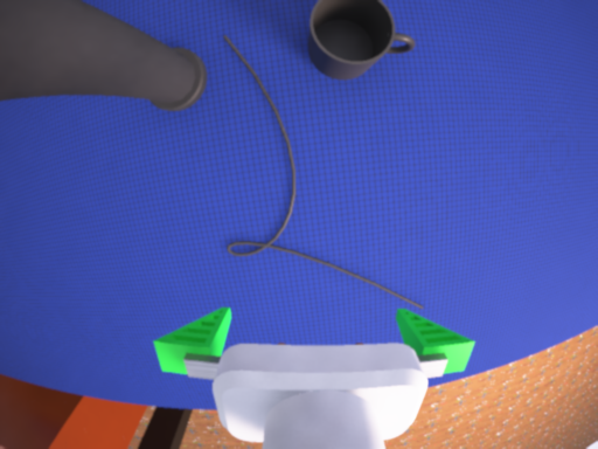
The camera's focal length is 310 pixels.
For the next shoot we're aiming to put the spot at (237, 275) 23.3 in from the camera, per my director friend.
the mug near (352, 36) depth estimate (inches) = 14
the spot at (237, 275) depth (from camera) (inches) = 18
